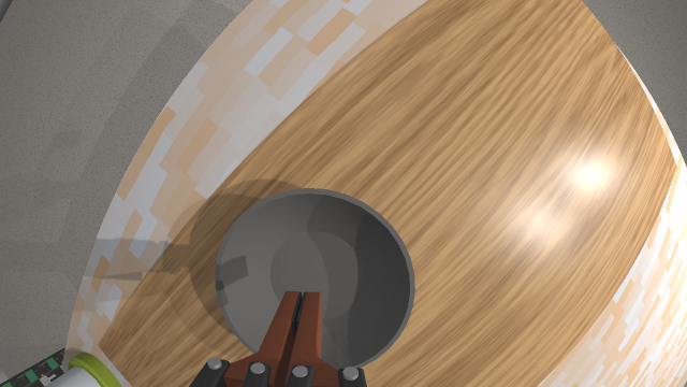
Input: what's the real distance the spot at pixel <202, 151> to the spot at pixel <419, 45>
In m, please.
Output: In the real scene, the spot at pixel <202, 151> and the spot at pixel <419, 45> are separated by 0.175 meters, point to point.
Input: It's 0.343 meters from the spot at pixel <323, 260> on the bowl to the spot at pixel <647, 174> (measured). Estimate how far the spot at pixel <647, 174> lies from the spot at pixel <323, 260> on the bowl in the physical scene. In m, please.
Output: Measured in 3D, the distance from the spot at pixel <323, 260> on the bowl to the spot at pixel <647, 174> is 0.343 meters.
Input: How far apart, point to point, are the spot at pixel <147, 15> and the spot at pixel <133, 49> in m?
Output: Straight-line distance, the spot at pixel <147, 15> to the spot at pixel <133, 49>: 0.21 meters.
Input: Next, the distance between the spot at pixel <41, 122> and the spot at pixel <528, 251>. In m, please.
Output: The straight-line distance between the spot at pixel <41, 122> and the spot at pixel <528, 251> is 2.385 meters.
